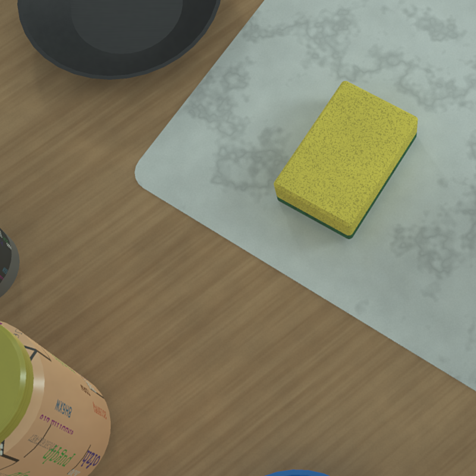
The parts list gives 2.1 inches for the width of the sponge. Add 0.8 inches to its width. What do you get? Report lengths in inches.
2.9 inches
